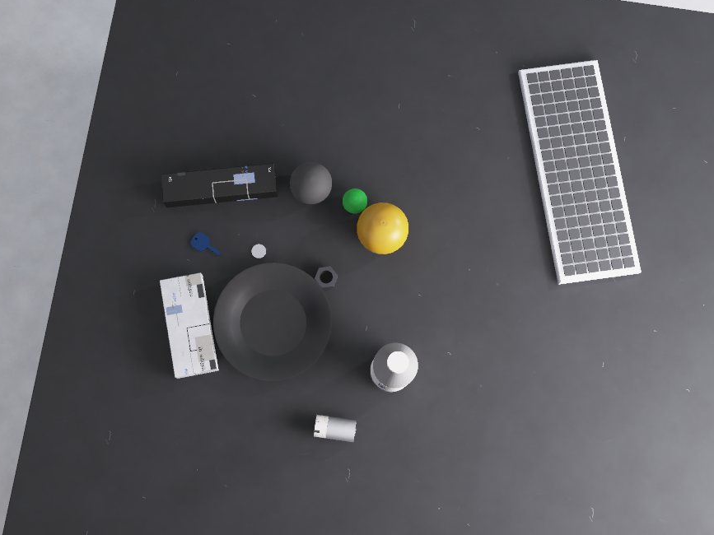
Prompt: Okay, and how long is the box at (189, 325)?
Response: 0.15 meters.

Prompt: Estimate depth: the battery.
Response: 1.51 meters.

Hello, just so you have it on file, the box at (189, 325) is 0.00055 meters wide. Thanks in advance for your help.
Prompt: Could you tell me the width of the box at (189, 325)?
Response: I think there's been a mix-up: it looks like 0.07 meters, not 0.00055 meters.

